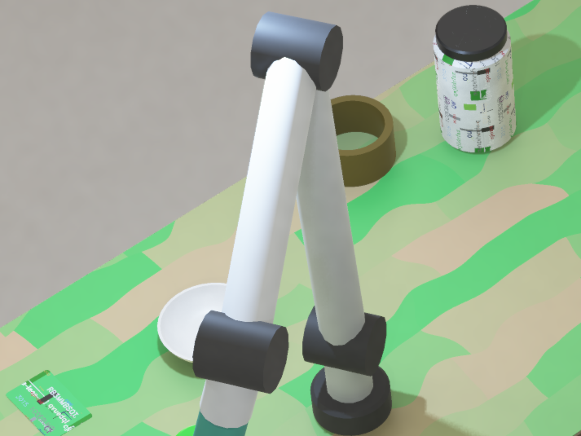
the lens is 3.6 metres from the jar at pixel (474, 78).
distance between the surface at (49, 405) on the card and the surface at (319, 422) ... 0.25 metres.
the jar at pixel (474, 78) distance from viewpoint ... 3.6 metres.
